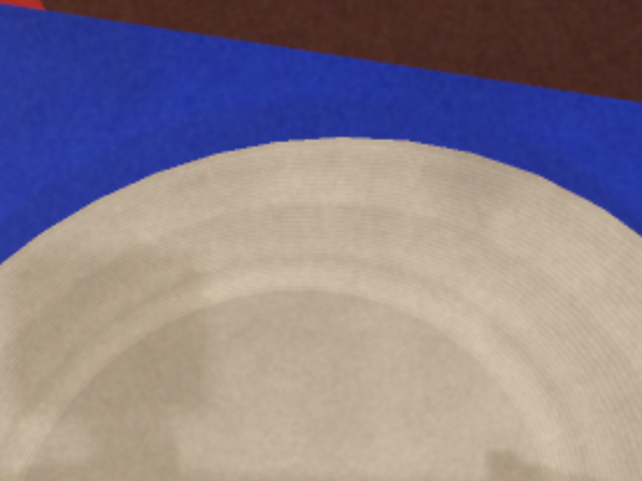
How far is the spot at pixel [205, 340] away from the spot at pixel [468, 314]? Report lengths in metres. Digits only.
0.082
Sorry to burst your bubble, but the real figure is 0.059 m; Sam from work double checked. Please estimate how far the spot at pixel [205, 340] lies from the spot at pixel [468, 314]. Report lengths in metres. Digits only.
0.059
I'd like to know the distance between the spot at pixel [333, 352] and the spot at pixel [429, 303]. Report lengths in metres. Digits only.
0.023
